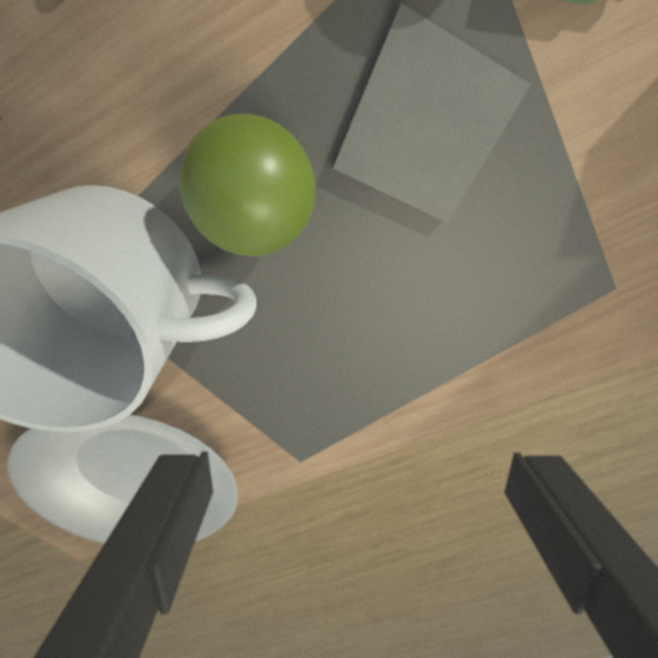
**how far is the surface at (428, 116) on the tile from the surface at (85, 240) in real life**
15.3 cm

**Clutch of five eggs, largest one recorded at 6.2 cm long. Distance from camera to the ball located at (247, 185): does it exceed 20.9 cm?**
no

